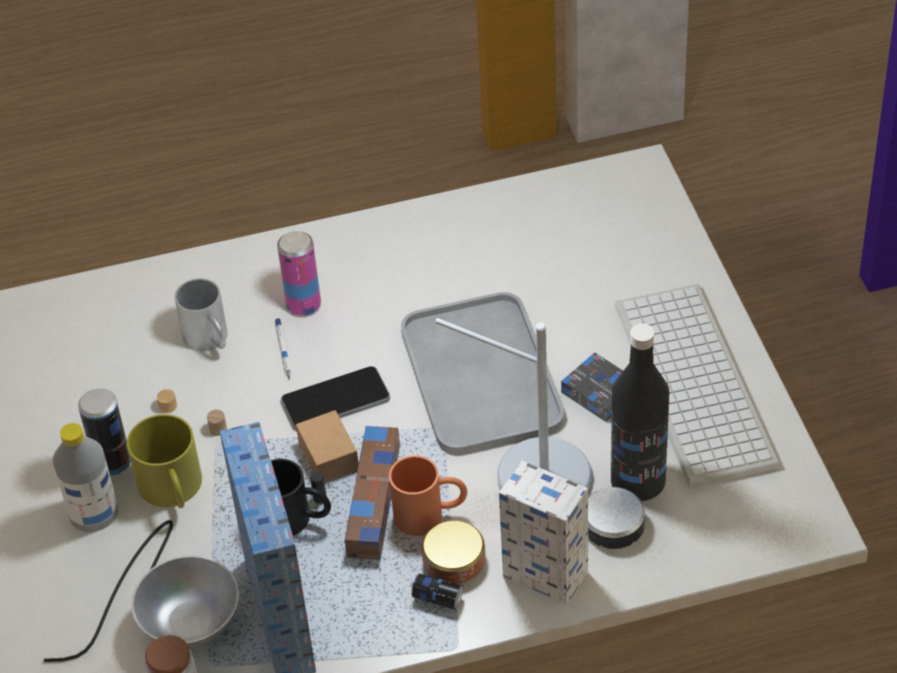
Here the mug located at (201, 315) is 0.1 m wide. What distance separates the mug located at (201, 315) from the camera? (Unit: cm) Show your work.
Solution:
Physical span ≈ 10.0 cm (from the question)
Edge pixels: (179, 319), (223, 311)
Span in the image = √((223 − 179)² + (319 − 311)²) = 45 px
Focal length ≈ 2130 px
Distance from the camera = focal length × physical span / span in the image = 2130 × 10.0 / 45 = 473.3 cm
